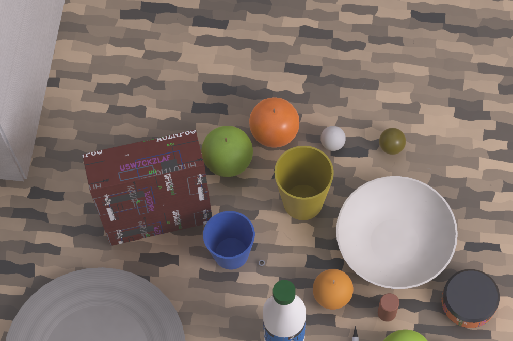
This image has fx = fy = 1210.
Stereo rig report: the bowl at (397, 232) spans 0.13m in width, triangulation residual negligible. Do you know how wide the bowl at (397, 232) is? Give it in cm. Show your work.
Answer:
Physical size = 13.0 cm, as given
There's nothing to calculate: the width is 13.0 cm.
